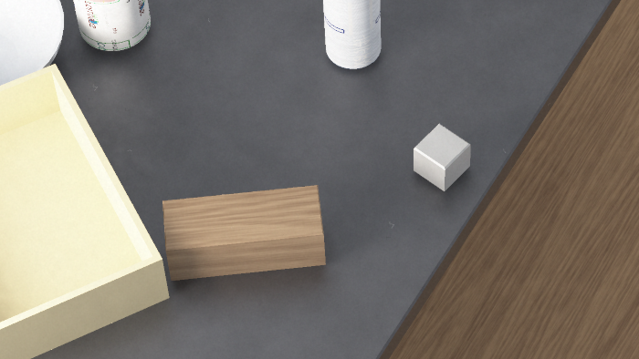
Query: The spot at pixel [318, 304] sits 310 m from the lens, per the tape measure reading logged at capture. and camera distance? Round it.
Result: About 1.8 m, going by the photo. Is 310 m a typo?
